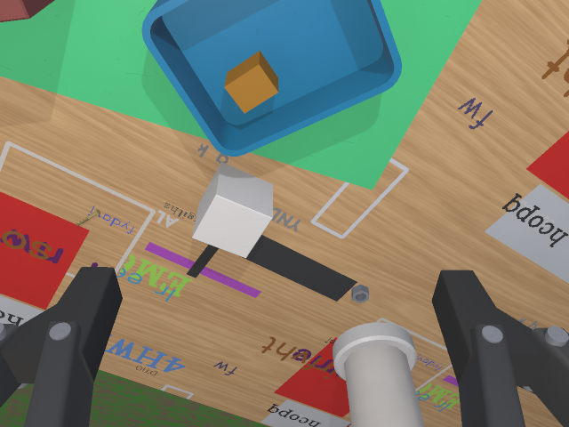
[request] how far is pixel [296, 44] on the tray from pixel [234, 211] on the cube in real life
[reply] Around 126 millimetres, point to point.
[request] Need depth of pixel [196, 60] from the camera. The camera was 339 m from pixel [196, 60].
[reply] That 339 m doesn't fit this picture. I'd estimate 339 millimetres.
